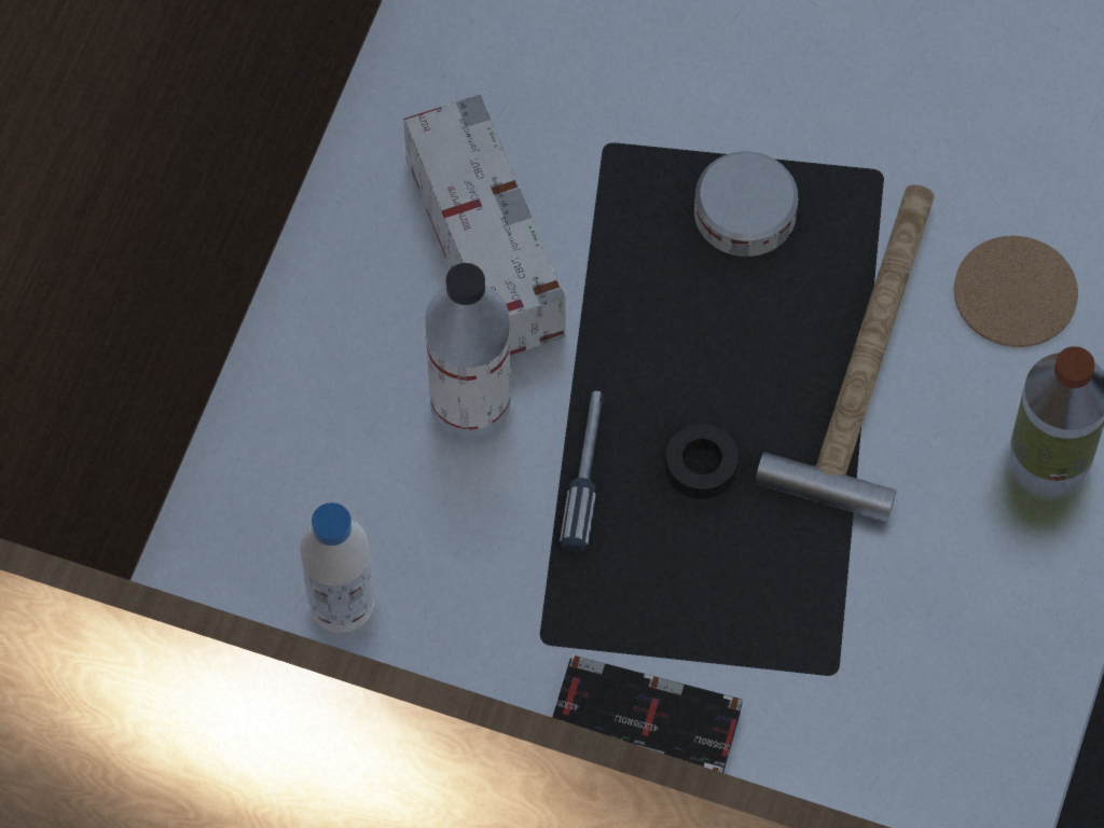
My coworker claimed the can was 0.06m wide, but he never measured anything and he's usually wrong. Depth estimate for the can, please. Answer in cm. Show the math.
Actual size ~ 8.4 cm
Opposite edges: (694, 204), (797, 204)
Size in pixels = 797 - 694 = 103 px
Focal length ~ 3830 px
Depth = focal length * actual size / size in pixels = 3830 * 8.4 / 103 = 312.3 cm
